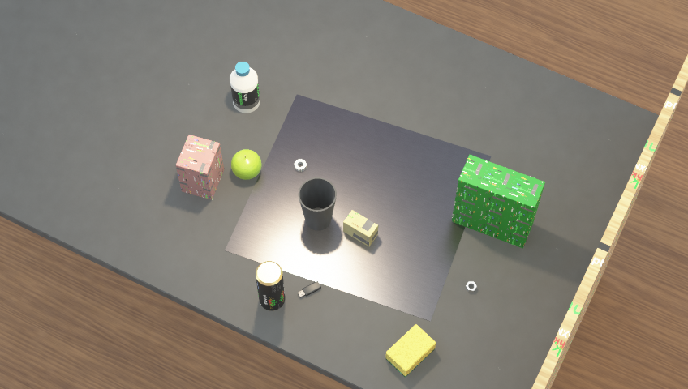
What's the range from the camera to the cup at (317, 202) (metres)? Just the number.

2.68

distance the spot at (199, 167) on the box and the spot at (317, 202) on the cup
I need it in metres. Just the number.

0.26

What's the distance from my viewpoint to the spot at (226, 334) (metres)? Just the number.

3.49

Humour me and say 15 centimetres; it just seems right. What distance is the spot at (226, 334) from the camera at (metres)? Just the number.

3.49

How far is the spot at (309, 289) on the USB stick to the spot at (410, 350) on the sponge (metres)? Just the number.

0.25

